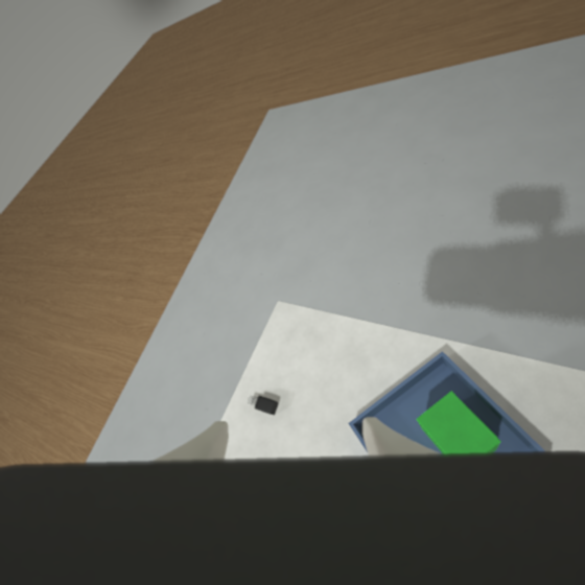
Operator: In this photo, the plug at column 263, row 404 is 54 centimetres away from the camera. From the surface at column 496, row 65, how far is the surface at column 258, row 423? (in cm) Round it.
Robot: It comes to 91 centimetres.
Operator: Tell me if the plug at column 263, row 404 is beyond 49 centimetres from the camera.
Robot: yep
